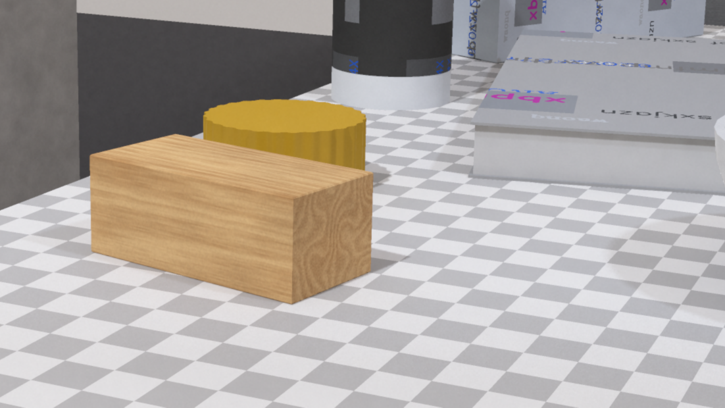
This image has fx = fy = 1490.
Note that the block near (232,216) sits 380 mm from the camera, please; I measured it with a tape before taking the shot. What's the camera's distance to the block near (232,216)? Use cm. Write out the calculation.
Distance ≈ 38.0 cm (given)
So the depth is 38.0 cm.
